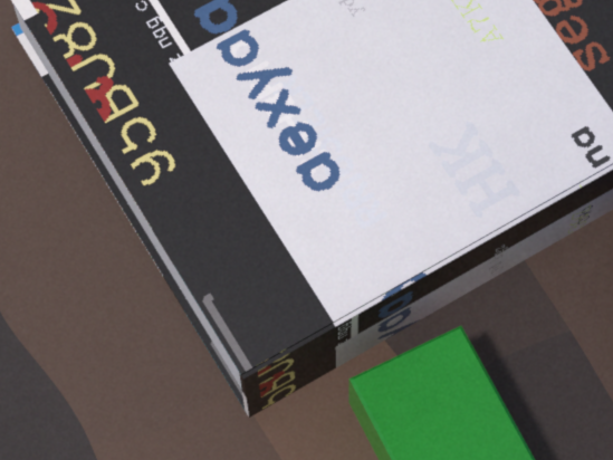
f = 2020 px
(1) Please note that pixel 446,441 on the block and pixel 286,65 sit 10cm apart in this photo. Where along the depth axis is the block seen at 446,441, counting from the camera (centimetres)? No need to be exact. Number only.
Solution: 47
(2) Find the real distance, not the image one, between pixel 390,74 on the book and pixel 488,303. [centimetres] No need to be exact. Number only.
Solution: 6
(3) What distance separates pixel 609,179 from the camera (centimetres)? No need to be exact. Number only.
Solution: 49
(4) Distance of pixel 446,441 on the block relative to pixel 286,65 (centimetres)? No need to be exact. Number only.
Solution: 10
